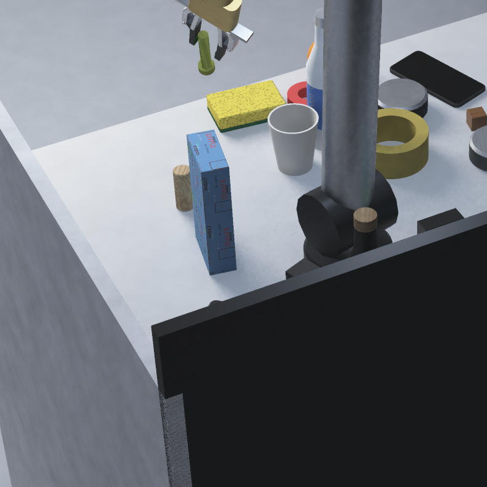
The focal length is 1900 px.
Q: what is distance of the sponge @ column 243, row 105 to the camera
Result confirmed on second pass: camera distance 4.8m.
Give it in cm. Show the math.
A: Depth = 480.0 cm (given)
No estimate is needed, so the answer is 480.0 cm.
